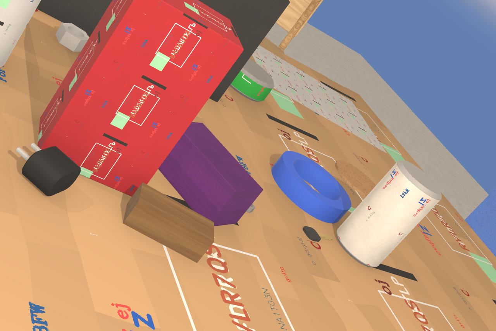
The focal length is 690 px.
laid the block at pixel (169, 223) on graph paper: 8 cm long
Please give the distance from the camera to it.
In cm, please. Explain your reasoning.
True size ≈ 8.0 cm (given)
Endpoints: (129, 200), (210, 246)
Size in the image = √((210 − 129)² + (246 − 200)²) = 93 px
Depth = focal length × true size / size in the image = 690 × 8.0 / 93 = 59.4 cm
